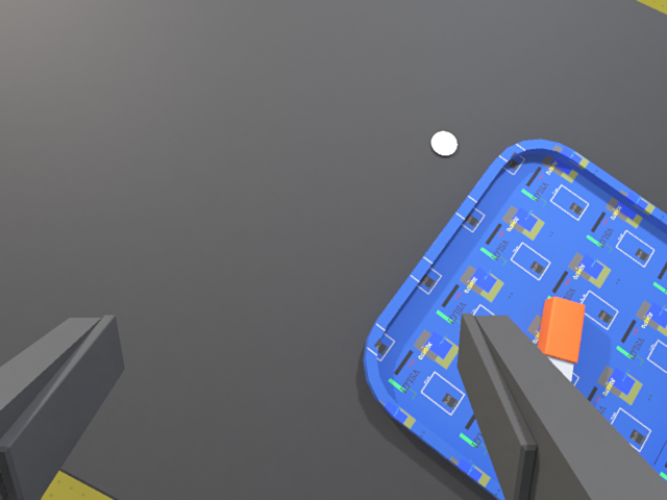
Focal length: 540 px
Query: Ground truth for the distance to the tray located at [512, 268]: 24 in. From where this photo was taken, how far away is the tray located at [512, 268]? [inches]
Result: No need to estimate: it's 24 in.
